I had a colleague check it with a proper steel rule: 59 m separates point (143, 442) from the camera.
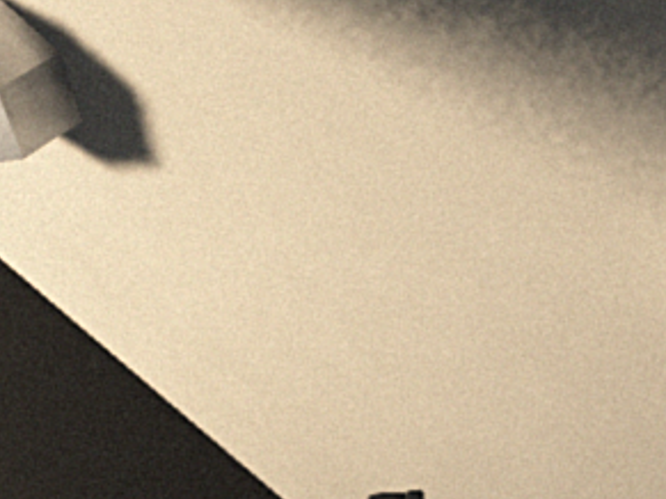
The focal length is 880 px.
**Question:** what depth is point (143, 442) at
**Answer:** 59 m can't be right. It looks like about 59.4 centimeters.

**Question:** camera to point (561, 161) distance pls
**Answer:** 14.6 centimeters

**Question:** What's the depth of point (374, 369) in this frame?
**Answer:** 22.5 centimeters

